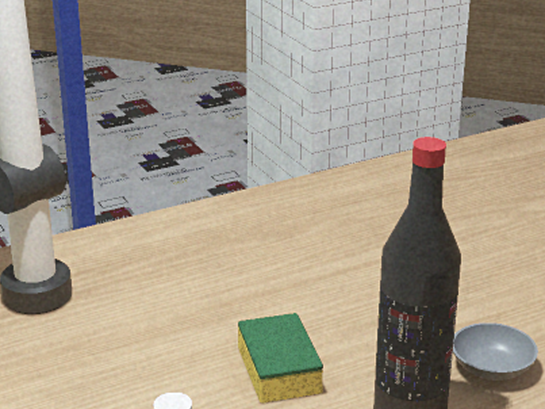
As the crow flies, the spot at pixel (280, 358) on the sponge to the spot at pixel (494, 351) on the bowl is 0.25 metres.
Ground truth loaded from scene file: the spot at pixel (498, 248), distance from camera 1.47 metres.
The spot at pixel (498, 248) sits 1.47 metres from the camera.
